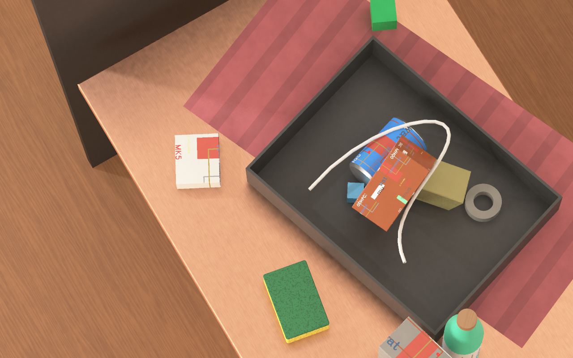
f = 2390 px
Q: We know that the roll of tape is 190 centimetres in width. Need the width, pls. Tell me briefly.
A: That 190 centimetres doesn't fit this picture. I'd estimate 6 centimetres.
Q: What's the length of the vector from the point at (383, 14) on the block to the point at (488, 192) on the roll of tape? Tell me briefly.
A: Around 34 centimetres.
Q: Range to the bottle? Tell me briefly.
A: Maybe 358 centimetres.
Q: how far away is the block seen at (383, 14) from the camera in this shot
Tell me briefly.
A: Maybe 388 centimetres.
